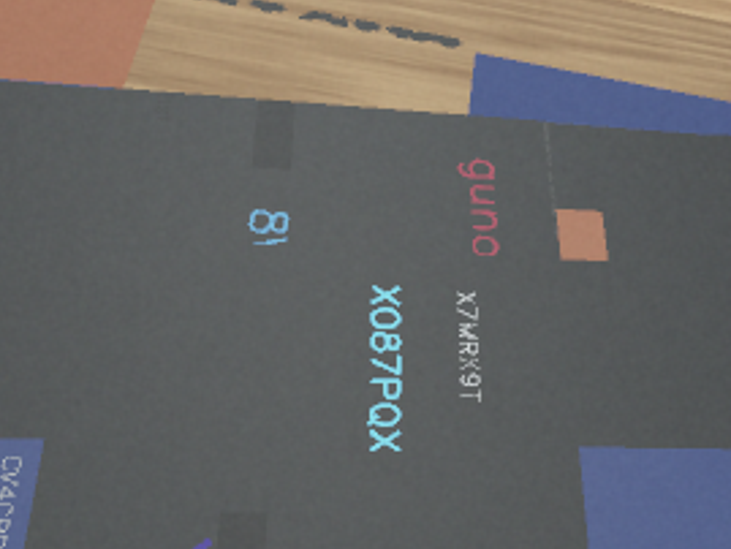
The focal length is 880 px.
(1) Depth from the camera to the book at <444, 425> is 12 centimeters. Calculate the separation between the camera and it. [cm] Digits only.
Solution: 12
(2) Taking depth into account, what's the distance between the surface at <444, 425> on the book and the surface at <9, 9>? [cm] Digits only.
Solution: 10.6
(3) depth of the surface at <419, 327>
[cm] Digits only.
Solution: 12.6
